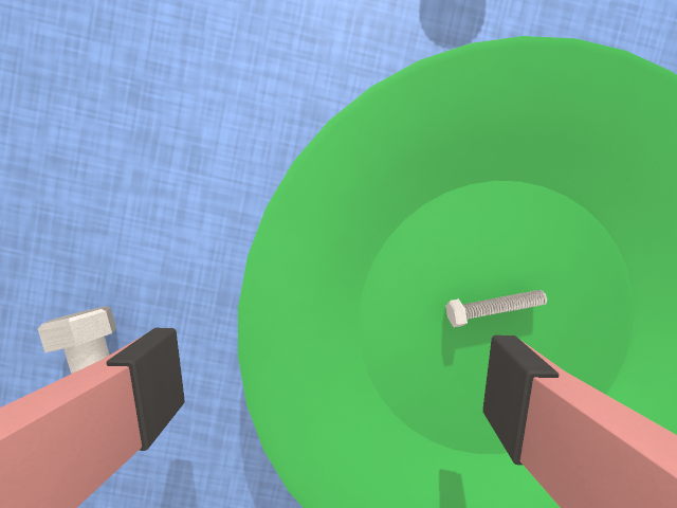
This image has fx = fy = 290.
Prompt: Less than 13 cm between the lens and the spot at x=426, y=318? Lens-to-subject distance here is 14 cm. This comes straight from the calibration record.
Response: No

